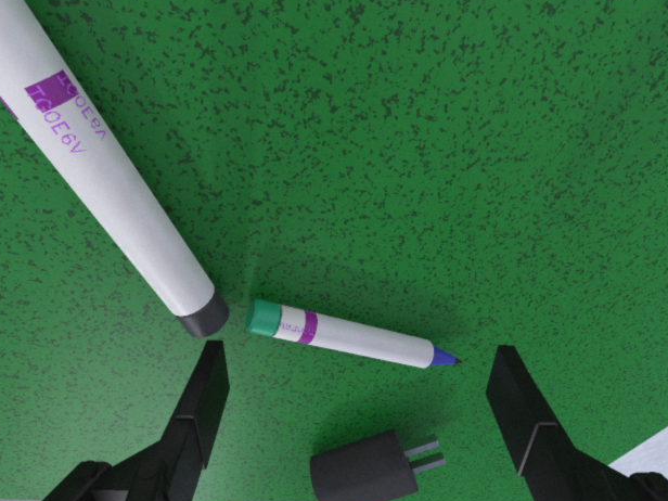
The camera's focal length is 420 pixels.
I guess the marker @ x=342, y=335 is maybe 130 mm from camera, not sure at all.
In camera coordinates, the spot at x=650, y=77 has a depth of 125 mm.
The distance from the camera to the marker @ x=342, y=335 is 155 mm.
